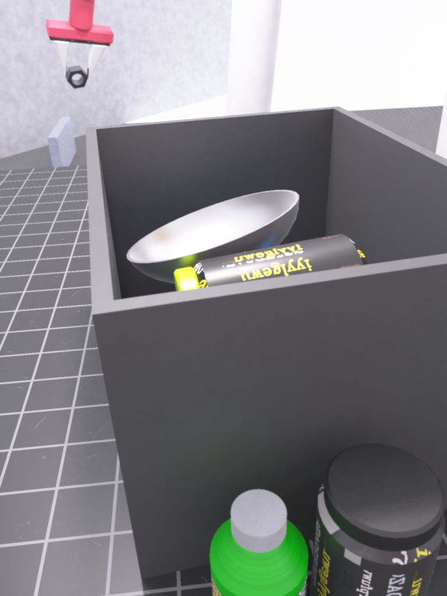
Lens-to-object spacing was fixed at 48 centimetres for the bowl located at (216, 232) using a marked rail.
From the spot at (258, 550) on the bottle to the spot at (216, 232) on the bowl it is 29.5 centimetres.
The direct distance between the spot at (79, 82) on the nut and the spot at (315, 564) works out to 92.8 centimetres.
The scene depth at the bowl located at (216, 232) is 48 centimetres.
